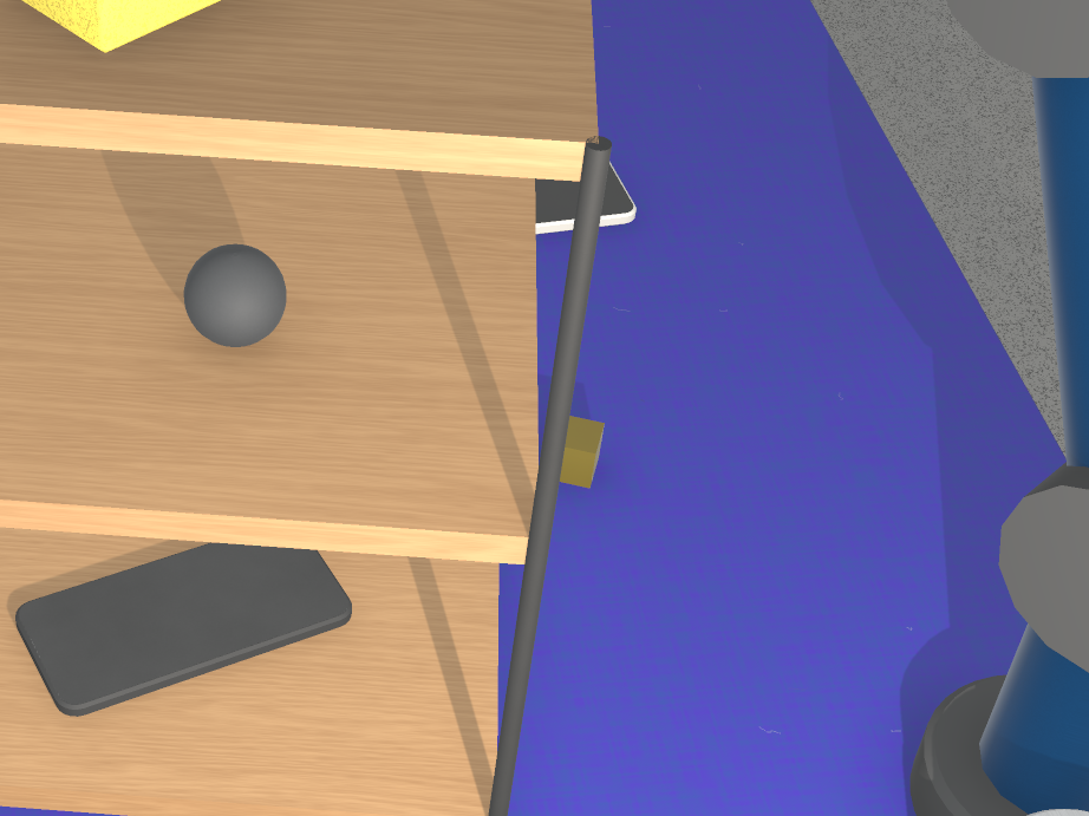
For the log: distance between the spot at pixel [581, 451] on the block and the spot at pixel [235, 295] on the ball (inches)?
It's about 12 inches.
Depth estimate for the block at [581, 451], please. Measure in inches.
That's 41.6 inches.
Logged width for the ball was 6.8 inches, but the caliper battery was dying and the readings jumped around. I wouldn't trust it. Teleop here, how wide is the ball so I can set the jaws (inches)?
1.6 inches
